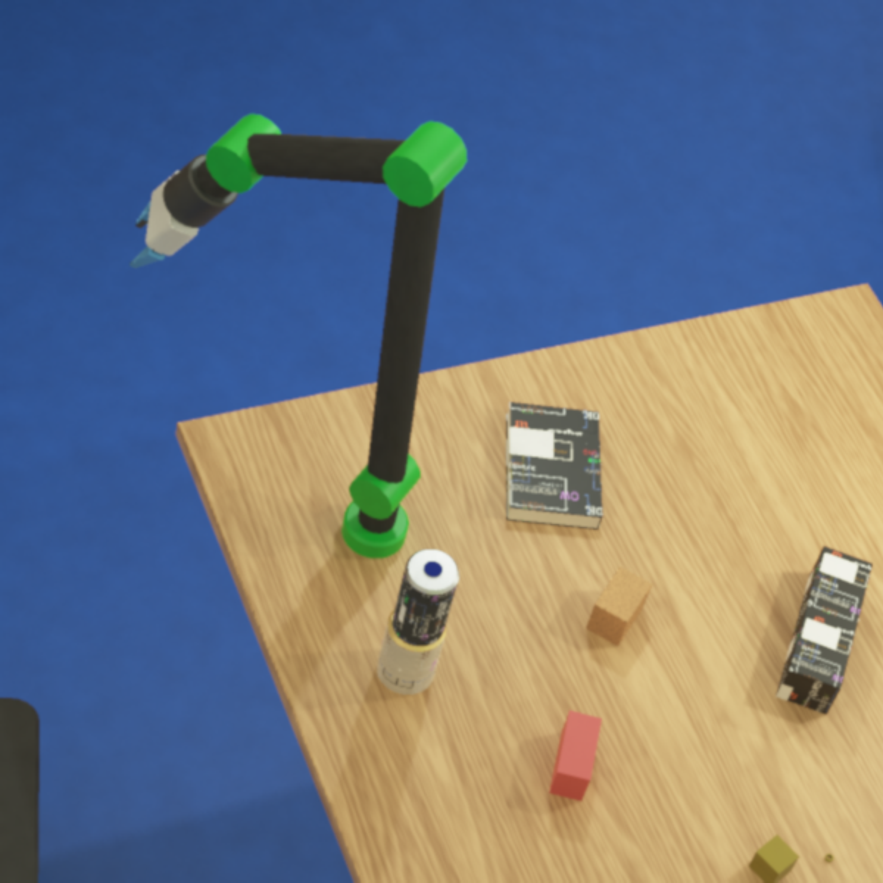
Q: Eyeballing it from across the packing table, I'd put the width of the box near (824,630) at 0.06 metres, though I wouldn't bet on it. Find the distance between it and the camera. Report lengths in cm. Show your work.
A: Real size ≈ 7.8 cm
Opposite edges: (796, 622), (853, 638)
Apparent size = √((853 − 796)² + (638 − 622)²) = 59 px
Focal length ≈ 2200 px
Distance from the camera = focal length × real size / apparent size = 2200 × 7.8 / 59 = 290.8 cm
